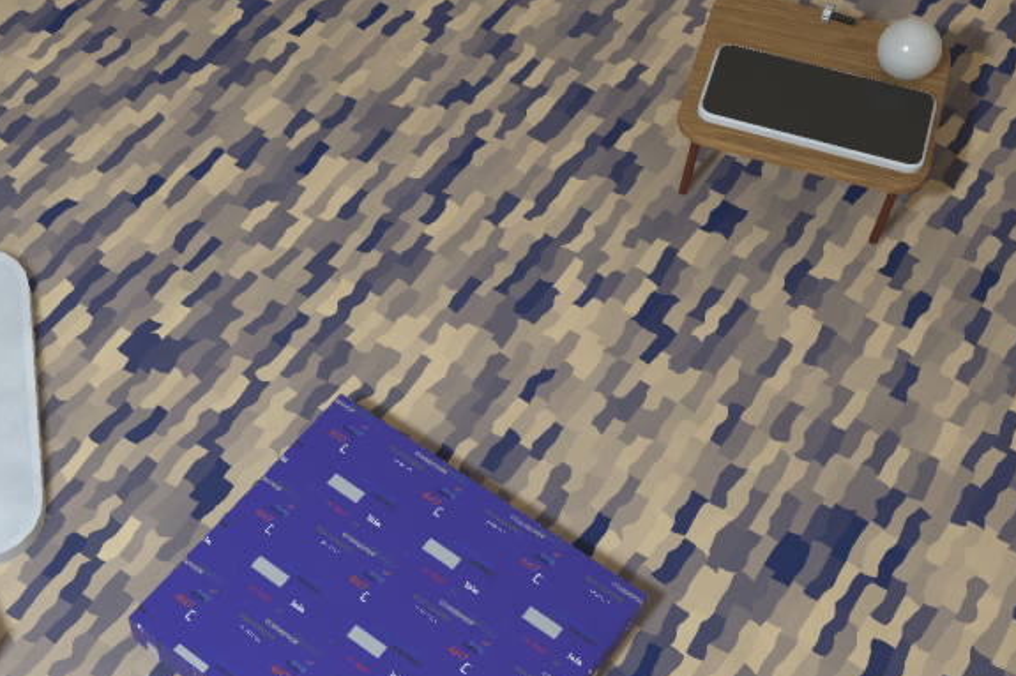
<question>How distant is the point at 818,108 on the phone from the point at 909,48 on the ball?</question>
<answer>It's about 0.072m.</answer>
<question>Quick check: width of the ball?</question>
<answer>Around 0.042m, I'd say.</answer>
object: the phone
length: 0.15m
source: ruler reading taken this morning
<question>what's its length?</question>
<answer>It's 0.15m long.</answer>
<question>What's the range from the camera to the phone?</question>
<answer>1.1m from the camera.</answer>
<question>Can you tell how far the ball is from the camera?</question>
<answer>That's 1.094m.</answer>
